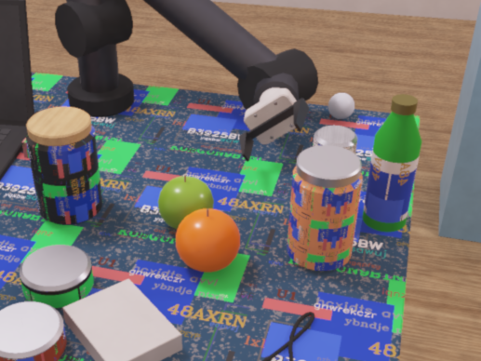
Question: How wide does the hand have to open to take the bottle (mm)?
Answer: 54

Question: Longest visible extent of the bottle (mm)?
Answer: 182

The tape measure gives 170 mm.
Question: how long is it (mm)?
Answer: 170

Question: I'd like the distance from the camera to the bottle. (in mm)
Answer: 827

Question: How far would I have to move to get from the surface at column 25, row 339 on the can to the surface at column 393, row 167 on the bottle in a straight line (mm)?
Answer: 451

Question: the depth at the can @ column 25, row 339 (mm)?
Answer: 702

